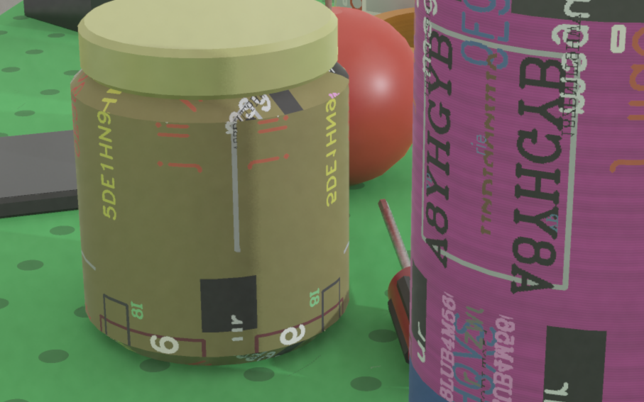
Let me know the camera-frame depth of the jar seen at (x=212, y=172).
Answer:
0.443 m
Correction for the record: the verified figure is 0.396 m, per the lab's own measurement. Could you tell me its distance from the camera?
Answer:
0.396 m
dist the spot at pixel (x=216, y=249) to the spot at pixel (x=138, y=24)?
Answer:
0.064 m
